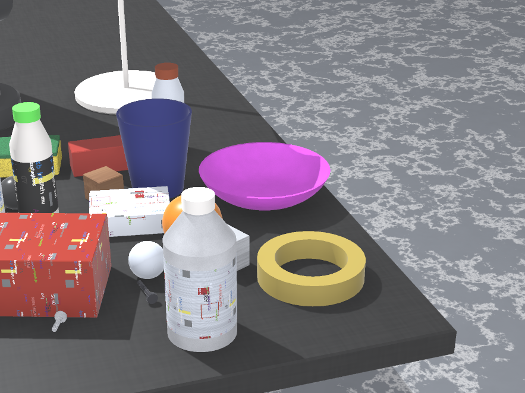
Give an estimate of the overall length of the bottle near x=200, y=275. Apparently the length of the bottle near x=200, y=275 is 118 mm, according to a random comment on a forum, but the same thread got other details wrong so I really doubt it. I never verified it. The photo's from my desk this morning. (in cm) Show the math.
Distance ≈ 88.9 cm
Edge pixels: (198, 187), (201, 351)
Size in the image = √((201 - 198)² + (351 - 187)²) = 164 px
Focal length ≈ 970 px
Physical size = distance · size in the image / focal length = 88.9 · 164 / 970 = 15.0 cm
